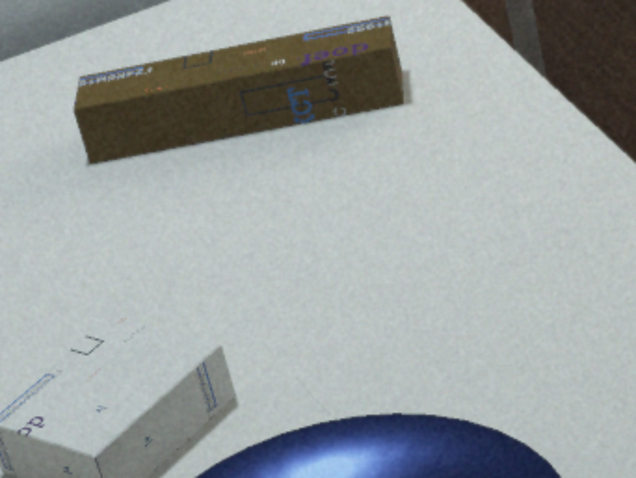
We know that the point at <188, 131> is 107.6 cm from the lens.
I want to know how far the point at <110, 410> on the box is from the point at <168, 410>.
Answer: Straight line: 2.1 cm.
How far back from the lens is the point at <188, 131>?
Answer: The depth is 107.6 cm.
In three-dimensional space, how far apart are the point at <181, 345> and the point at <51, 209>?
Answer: 17.9 cm
